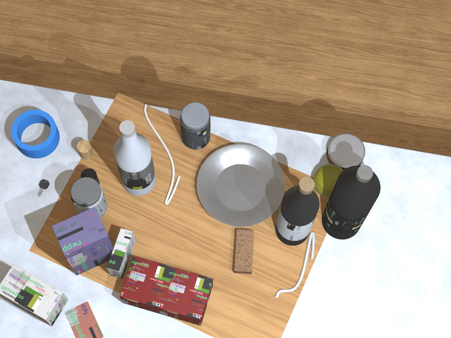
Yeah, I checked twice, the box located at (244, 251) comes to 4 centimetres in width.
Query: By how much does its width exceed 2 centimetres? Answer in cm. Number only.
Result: 2
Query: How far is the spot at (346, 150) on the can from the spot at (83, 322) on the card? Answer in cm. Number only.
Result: 71
